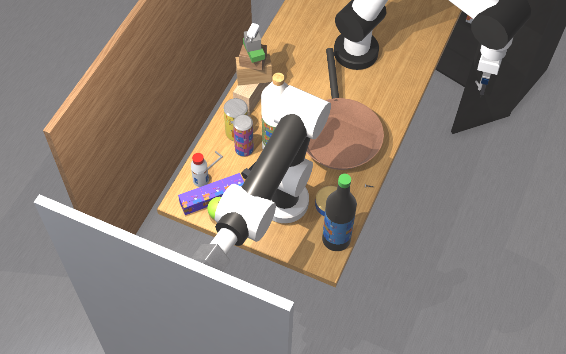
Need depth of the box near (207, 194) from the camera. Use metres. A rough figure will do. 2.3
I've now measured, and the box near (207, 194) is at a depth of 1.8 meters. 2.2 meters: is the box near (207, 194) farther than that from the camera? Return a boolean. false
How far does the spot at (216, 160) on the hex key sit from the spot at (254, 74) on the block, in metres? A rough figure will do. 0.2
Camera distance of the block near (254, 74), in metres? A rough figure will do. 1.9
